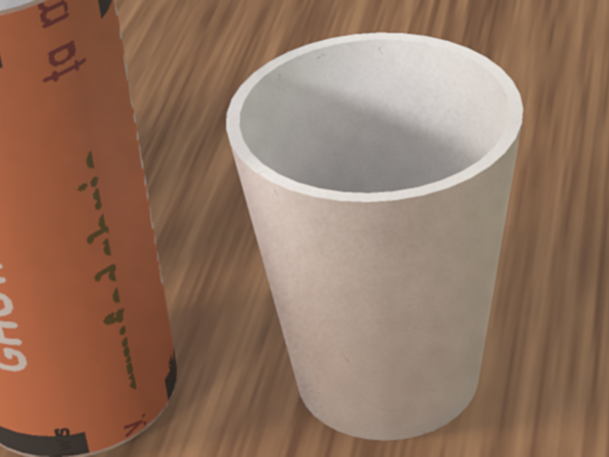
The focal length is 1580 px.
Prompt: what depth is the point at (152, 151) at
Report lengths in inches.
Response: 19.5 inches

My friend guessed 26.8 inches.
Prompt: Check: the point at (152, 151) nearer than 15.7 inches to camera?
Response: no

